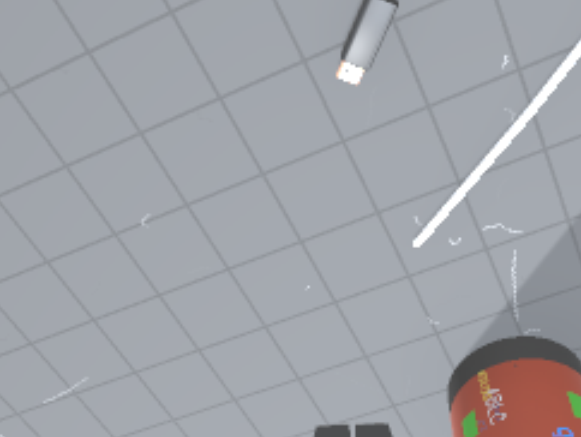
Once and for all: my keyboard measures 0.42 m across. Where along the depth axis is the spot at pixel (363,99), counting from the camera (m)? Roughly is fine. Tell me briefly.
It's 0.3 m away.
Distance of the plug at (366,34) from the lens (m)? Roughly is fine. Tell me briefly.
That's 0.28 m.
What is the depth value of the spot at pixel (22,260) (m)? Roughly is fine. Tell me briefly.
Maybe 0.34 m.
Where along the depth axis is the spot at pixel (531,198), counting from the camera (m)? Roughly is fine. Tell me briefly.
Somewhere near 0.31 m.
